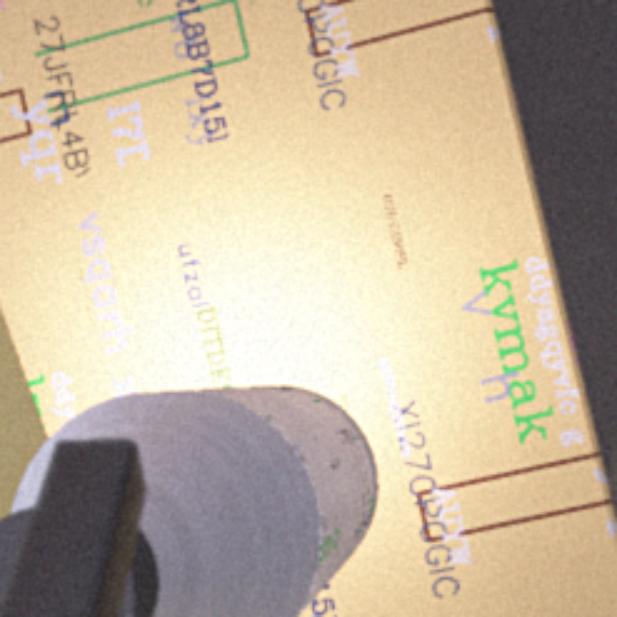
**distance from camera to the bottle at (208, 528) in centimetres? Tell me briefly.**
That's 21.3 cm.

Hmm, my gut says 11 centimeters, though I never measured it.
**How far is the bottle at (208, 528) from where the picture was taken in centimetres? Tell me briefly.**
It's roughly 21.3 cm from the lens.

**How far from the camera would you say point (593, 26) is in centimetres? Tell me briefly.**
That's 123.5 cm.

